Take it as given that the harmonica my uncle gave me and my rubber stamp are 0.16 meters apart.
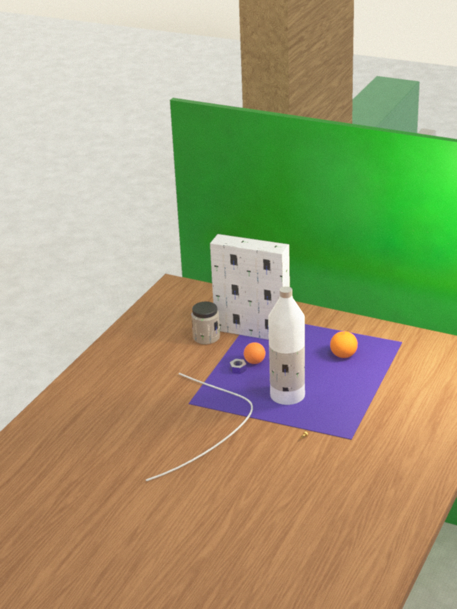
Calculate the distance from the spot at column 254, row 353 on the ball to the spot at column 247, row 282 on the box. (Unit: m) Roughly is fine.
0.2 meters
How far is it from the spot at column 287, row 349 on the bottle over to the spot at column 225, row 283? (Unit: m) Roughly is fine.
0.4 meters
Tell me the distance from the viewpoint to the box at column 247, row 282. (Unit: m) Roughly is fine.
3.1 meters
